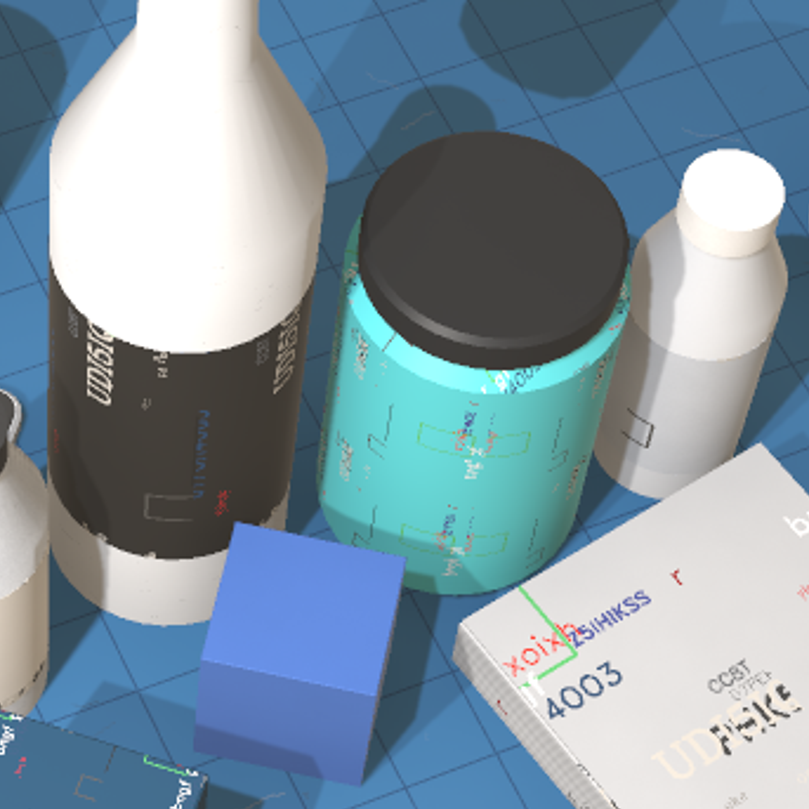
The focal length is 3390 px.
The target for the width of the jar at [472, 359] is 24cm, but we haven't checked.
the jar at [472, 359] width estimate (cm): 8
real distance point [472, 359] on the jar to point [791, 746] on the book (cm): 16
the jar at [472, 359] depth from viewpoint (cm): 96
